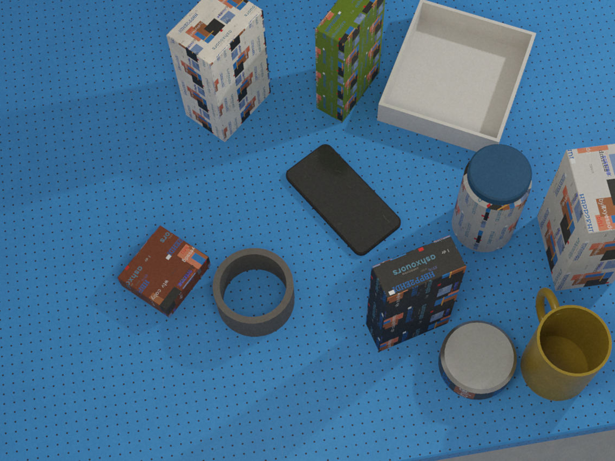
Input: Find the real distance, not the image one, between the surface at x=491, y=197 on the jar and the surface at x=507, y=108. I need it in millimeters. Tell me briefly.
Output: 205 mm or so.
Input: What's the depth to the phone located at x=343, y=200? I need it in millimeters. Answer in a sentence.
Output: The camera is 1267 mm from the phone located at x=343, y=200.
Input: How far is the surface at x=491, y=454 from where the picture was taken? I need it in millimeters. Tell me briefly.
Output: About 2048 mm from the camera.
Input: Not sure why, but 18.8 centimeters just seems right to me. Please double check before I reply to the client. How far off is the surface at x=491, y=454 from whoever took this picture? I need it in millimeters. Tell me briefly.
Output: Around 2048 mm.
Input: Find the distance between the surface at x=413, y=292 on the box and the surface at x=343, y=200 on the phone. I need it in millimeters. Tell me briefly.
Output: Close to 246 mm.
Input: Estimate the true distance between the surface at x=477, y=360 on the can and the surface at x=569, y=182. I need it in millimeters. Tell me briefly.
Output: Just about 221 mm.
